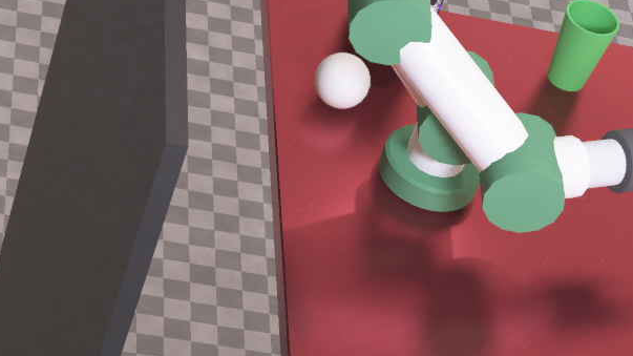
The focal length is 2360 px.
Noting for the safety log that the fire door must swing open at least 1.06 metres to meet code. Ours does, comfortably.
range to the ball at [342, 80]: 2.78 metres
